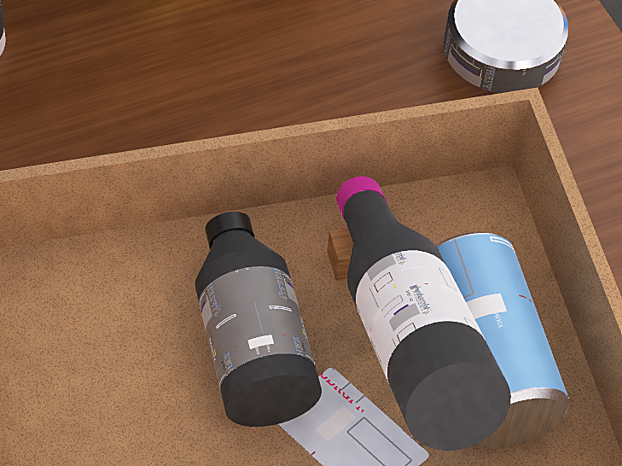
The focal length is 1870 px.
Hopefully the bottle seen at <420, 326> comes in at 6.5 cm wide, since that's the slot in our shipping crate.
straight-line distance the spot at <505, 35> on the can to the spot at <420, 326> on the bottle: 33.3 cm
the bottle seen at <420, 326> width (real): 5.9 cm
